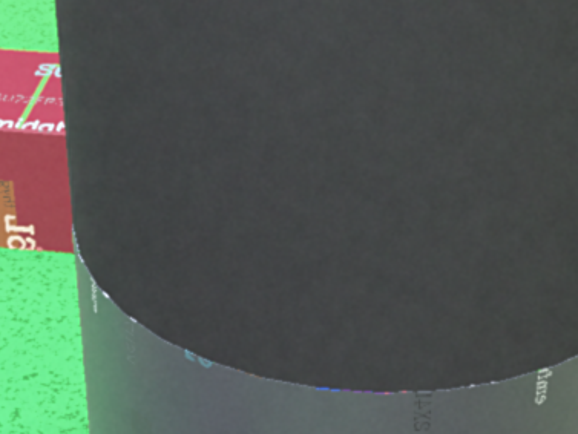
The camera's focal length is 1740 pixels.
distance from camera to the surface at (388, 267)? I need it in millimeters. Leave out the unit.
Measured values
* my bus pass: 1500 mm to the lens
180
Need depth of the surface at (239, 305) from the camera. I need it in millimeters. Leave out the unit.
187
